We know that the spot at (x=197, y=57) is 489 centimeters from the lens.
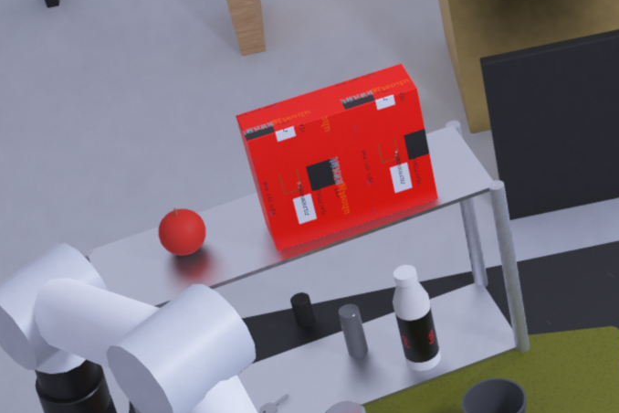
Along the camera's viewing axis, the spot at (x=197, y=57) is 489 centimeters out.
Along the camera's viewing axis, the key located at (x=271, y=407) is 223 centimeters out.
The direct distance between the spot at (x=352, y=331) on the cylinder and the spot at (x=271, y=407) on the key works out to 15 centimeters.
